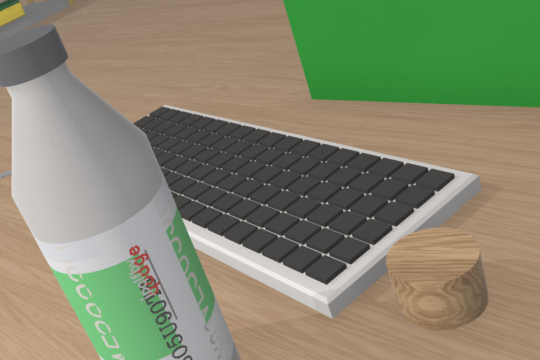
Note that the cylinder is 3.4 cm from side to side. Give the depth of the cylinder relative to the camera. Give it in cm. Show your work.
True size ~ 3.4 cm (given)
Edge pixels: (393, 288), (483, 270)
Apparent size = sqrt((483 - 393)**2 + (288 - 270)**2) = 92 px
Focal length ~ 680 px
Distance from the camera = focal length * true size / apparent size = 680 * 3.4 / 92 = 25.1 cm
